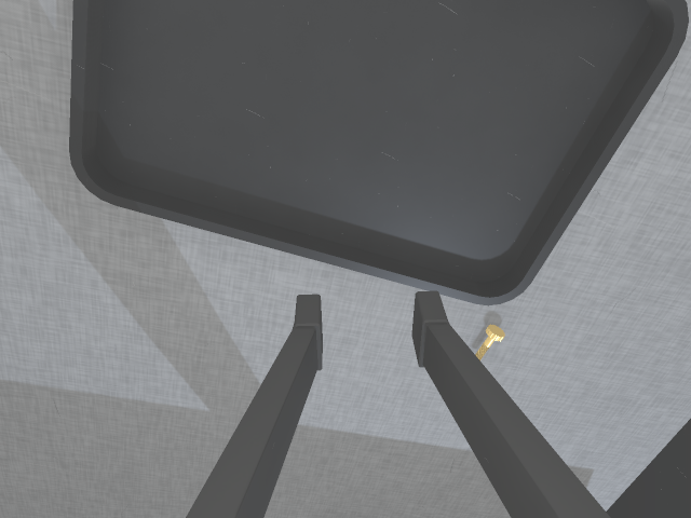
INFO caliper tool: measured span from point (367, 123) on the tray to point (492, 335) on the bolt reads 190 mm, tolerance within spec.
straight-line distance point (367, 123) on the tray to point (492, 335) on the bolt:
190 mm
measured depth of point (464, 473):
480 mm
